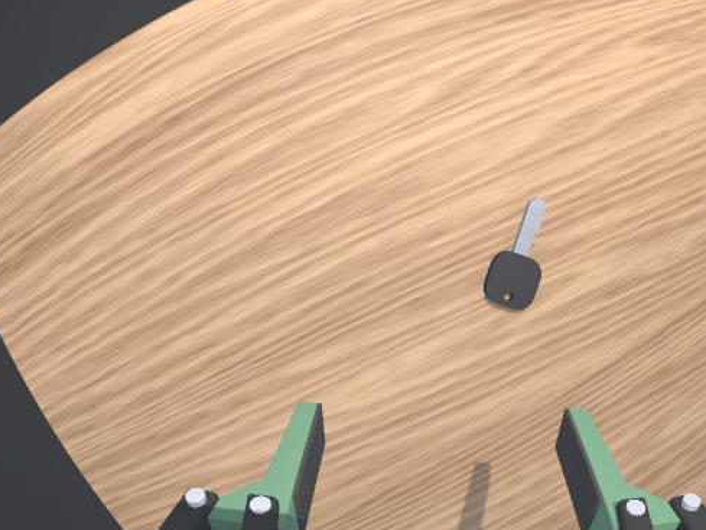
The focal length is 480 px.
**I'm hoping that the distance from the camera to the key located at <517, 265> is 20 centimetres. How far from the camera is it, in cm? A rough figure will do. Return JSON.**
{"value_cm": 19}

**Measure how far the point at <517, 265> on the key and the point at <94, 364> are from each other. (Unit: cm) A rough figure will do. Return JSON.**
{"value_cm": 19}

